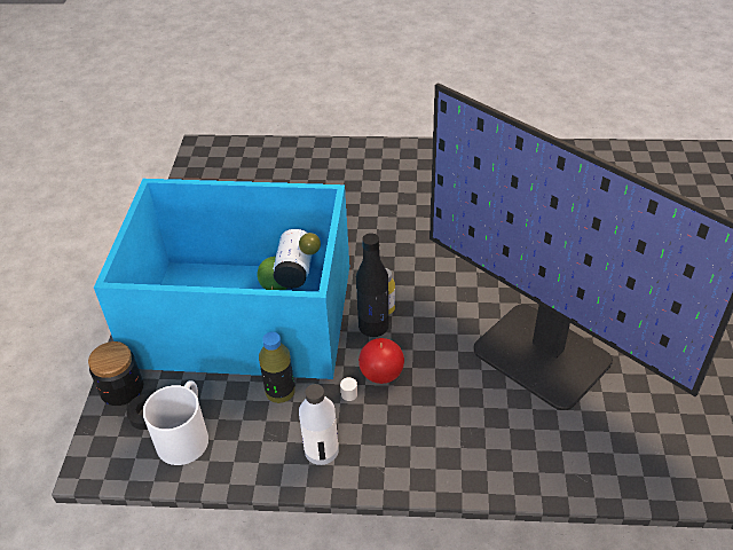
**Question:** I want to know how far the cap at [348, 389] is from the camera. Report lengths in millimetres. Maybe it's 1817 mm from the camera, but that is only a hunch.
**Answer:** Approximately 1460 mm.

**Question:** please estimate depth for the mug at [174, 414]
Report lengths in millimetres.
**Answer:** About 1435 mm.

